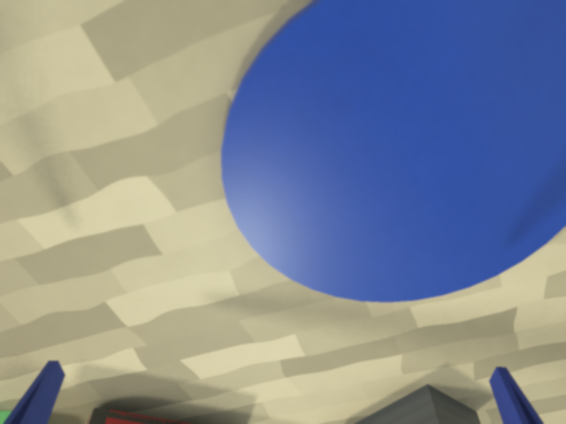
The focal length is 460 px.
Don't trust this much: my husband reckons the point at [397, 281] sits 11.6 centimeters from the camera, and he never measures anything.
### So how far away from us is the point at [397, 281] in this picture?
13.3 centimeters.

